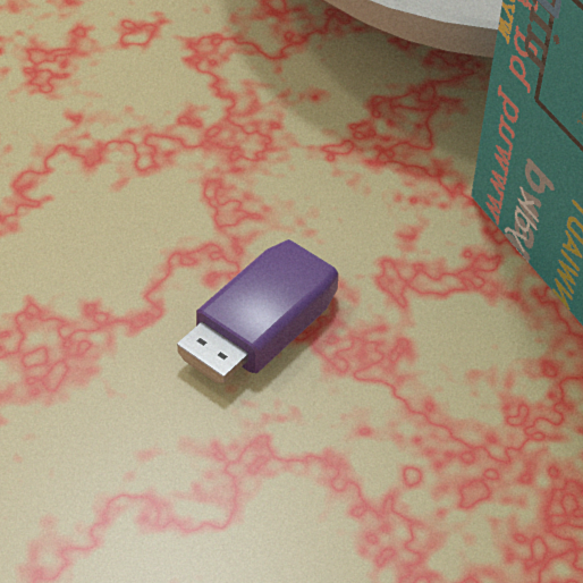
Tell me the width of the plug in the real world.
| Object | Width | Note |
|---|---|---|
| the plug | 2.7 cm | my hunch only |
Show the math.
Depth ≈ 38.1 cm
Endpoints: (229, 281), (287, 344)
Size in pixels = √((287 − 229)² + (344 − 281)²) = 86 px
Focal length ≈ 1660 px
Real size = depth × size in pixels / focal length = 38.1 × 86 / 1660 = 2.0 cm
